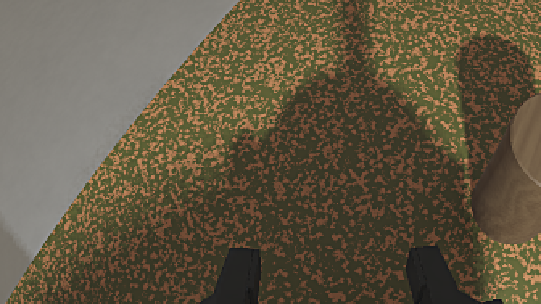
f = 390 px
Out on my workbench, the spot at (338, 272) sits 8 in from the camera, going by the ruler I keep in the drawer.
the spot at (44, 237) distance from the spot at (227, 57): 45 in.
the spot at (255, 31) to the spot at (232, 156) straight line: 4 in.
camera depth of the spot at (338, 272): 8 in.
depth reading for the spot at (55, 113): 54 in.
